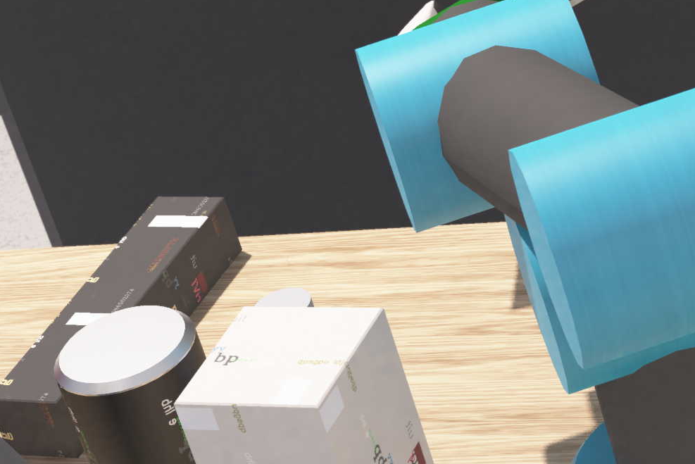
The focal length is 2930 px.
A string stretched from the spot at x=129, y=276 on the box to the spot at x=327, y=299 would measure 11 centimeters.
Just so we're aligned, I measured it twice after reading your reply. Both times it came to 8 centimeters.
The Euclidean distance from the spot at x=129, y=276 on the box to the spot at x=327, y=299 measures 8 centimeters.
